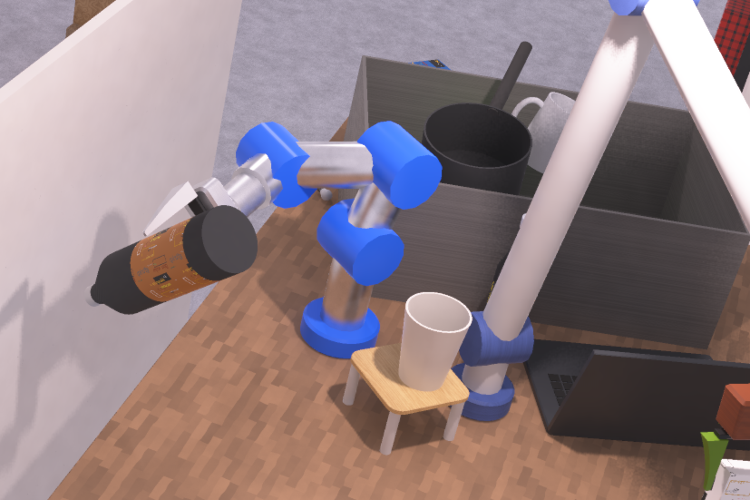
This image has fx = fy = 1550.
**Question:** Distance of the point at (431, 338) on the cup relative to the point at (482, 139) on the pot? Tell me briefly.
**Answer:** About 0.54 metres.

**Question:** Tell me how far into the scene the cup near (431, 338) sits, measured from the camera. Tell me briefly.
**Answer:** It's 2.05 metres away.

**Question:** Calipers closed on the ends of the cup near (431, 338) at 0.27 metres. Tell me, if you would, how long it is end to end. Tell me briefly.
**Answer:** 0.27 metres end to end.

